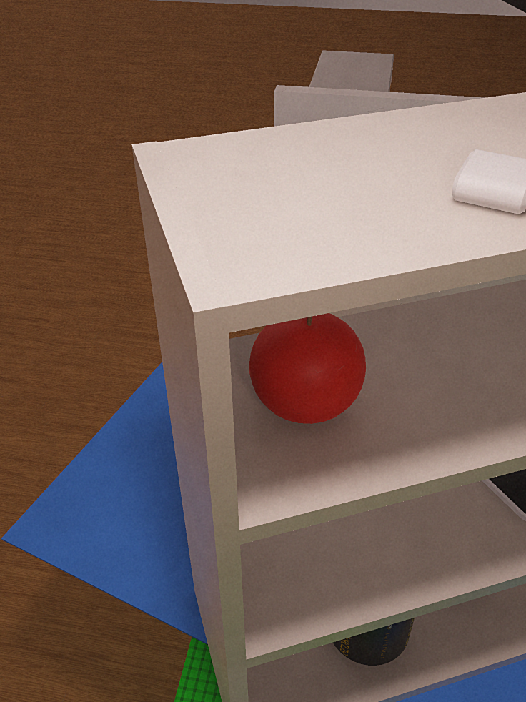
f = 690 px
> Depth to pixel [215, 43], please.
3.998 meters
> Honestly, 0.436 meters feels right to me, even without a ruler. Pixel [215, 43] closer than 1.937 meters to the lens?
nope
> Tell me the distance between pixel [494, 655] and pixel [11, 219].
2.335 meters
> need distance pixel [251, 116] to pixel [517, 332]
2.907 meters
